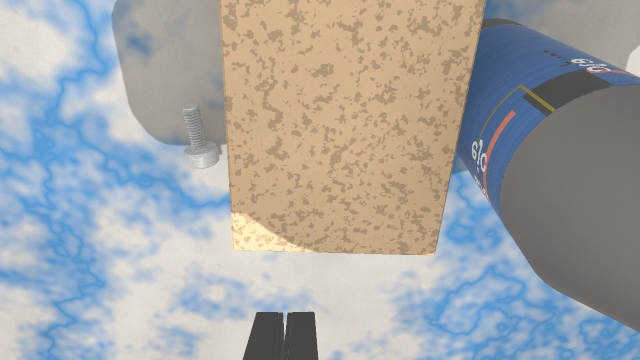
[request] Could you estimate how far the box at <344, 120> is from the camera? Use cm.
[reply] 15.2 centimeters from the camera.
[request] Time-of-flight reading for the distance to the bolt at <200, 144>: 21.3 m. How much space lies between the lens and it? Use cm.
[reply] Roughly 21.3 centimeters. The 21.3 m figure must have the wrong number or unit.
